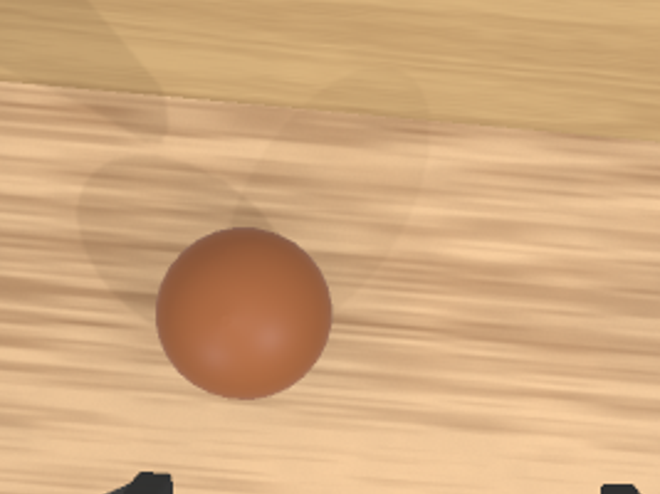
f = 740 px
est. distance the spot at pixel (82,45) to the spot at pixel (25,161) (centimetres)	4.7
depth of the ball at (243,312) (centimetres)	21.8
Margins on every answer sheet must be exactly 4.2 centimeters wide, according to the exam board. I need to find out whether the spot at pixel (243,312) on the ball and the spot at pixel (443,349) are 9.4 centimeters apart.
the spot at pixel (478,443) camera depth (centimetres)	26.6
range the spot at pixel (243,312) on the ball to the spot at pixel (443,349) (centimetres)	8.6
